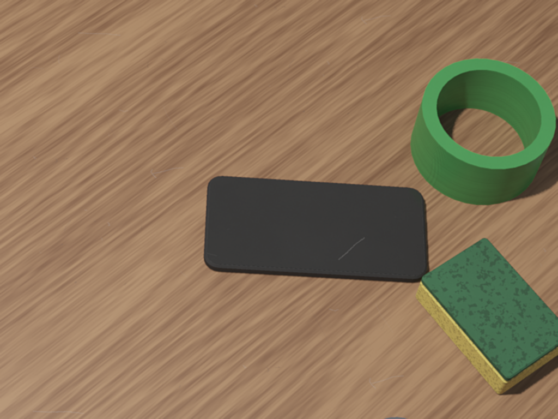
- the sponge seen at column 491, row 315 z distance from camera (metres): 0.91
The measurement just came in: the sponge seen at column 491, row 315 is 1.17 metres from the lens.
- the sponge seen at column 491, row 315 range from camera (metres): 1.17
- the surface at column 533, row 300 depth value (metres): 1.18
